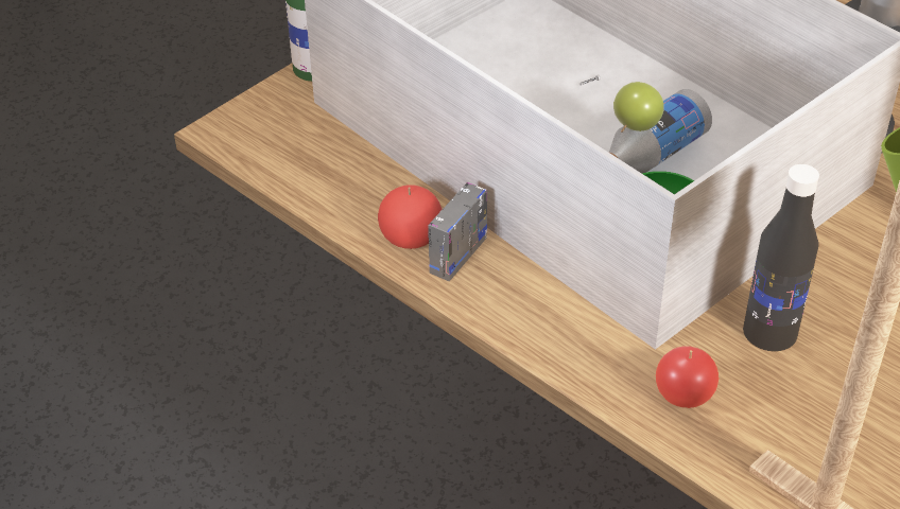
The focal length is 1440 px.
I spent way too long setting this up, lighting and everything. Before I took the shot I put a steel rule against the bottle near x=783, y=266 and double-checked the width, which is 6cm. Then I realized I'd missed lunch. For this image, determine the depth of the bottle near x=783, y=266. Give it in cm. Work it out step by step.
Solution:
Real size ≈ 6.0 cm (your figure)
Edge pixels: (758, 251), (814, 263)
Size in the image = √((814 − 758)² + (263 − 251)²) = 57 px
Depth = focal length × real size / size in the image = 1440 × 6.0 / 57 = 151.6 cm
